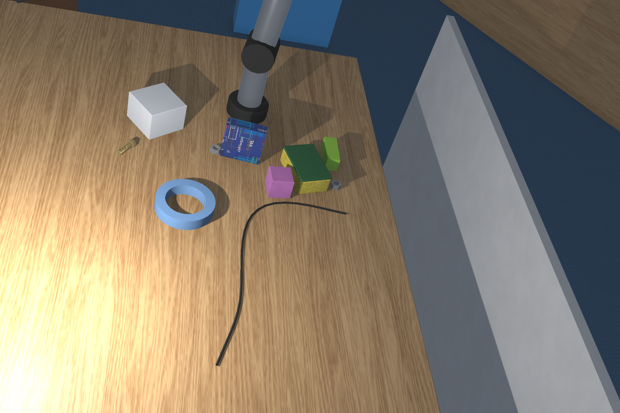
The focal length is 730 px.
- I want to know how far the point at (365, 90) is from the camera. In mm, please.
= 3059
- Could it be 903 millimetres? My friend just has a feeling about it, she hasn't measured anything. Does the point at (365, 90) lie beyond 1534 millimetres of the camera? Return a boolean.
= true
